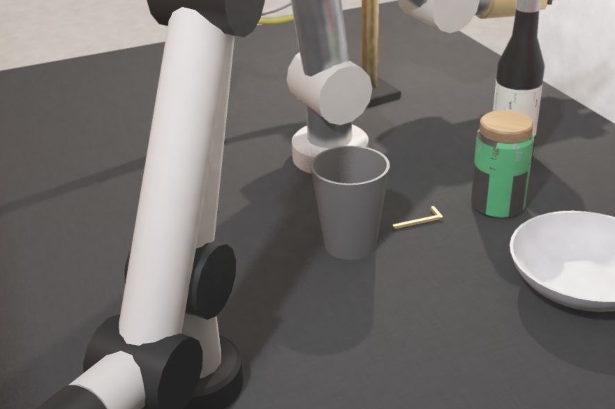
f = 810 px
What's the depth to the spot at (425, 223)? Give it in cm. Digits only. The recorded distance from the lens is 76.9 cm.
76.9
